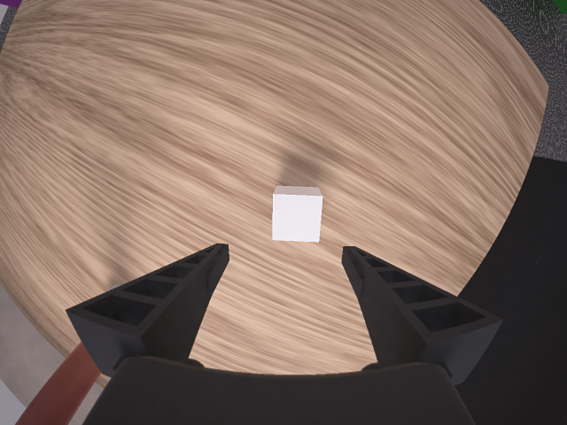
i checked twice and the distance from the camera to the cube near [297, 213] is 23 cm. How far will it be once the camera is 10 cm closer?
13 cm.
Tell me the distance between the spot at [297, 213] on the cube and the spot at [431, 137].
About 20.1 cm.
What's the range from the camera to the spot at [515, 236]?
About 43.4 cm.
